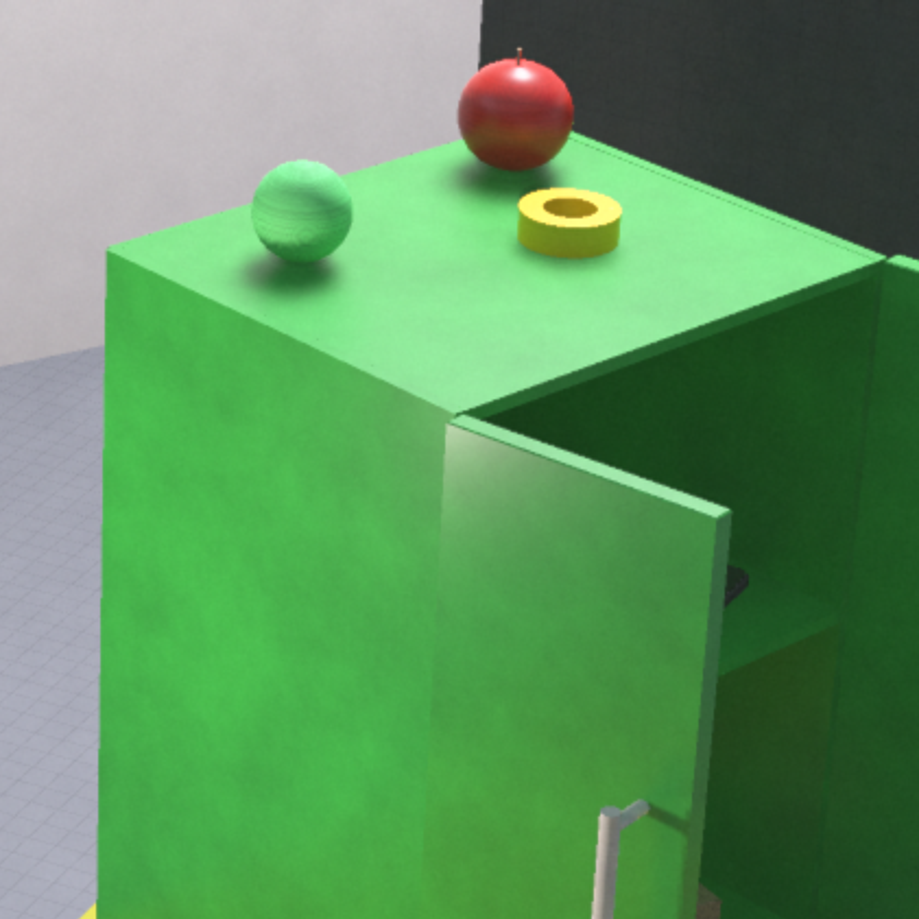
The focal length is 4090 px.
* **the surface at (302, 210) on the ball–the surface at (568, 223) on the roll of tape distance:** 16 cm.
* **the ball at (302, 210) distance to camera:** 225 cm.
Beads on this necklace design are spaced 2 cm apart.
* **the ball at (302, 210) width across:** 6 cm.
